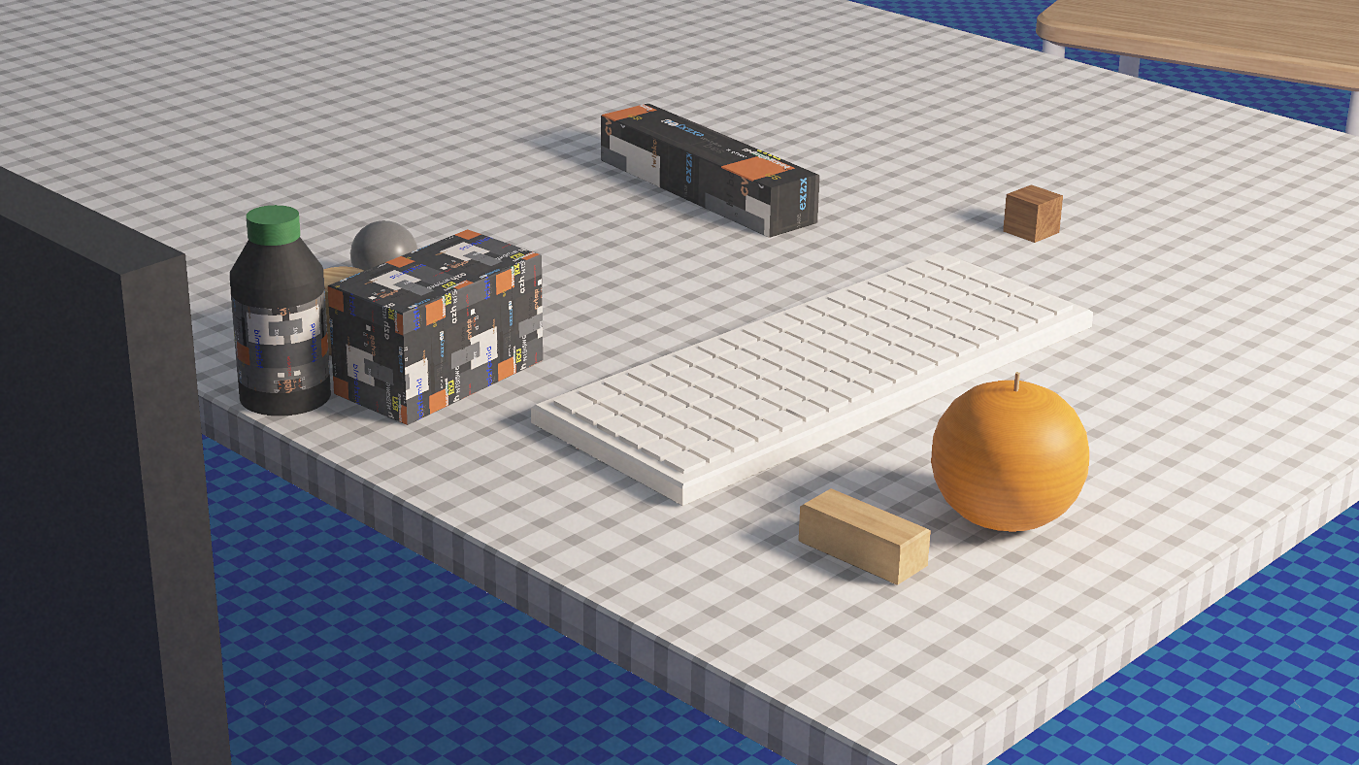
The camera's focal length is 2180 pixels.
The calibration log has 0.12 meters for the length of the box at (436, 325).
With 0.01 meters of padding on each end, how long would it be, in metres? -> Going by the figure you gave, it's 0.14 meters.
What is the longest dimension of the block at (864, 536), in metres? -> The true length of the block at (864, 536), not its pixel size, is 0.06 meters.
